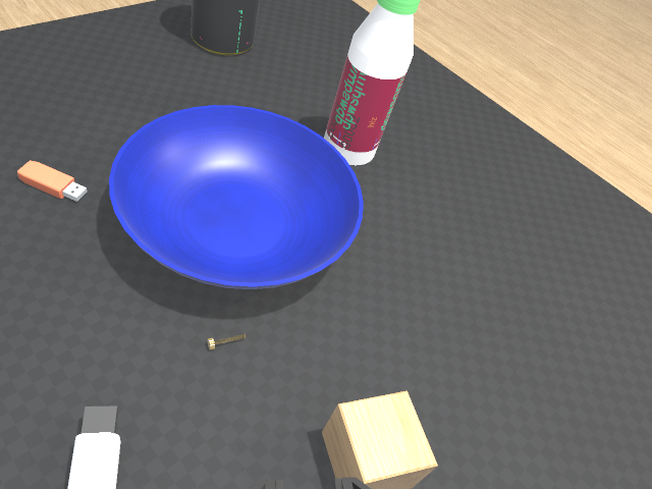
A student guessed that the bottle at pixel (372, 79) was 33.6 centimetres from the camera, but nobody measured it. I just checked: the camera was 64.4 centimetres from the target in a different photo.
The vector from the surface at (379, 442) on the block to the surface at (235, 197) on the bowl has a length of 22 centimetres.
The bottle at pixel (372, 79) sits 42.4 centimetres from the camera.
